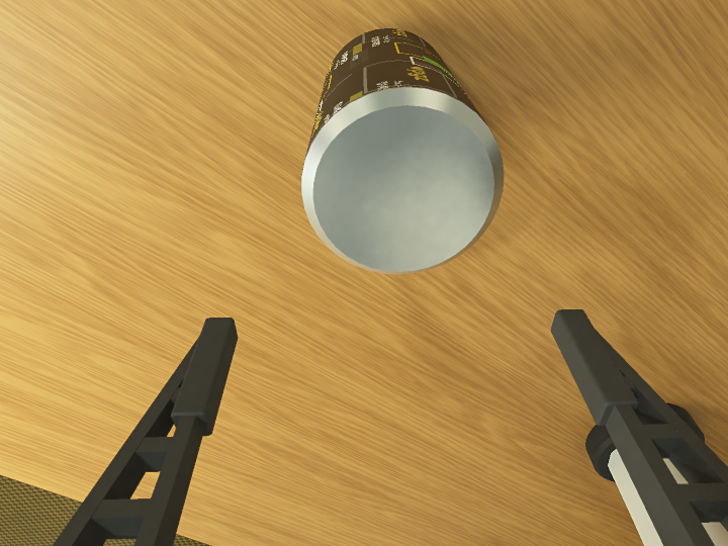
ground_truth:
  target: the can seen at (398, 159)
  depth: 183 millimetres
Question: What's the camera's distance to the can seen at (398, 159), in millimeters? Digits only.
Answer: 183

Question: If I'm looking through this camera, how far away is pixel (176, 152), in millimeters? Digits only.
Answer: 338

